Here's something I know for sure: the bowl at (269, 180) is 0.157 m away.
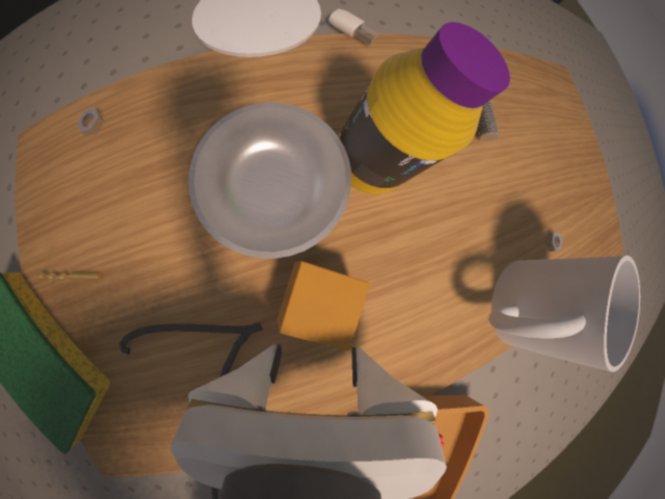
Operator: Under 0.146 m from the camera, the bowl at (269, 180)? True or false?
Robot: false
